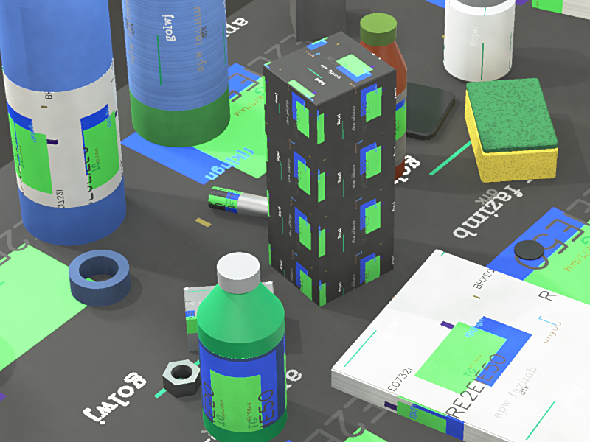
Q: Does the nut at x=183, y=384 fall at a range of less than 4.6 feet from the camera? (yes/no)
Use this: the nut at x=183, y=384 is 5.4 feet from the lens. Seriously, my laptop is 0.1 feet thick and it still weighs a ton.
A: No
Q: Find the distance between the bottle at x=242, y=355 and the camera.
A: 5.1 feet
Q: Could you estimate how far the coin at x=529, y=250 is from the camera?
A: 5.9 feet
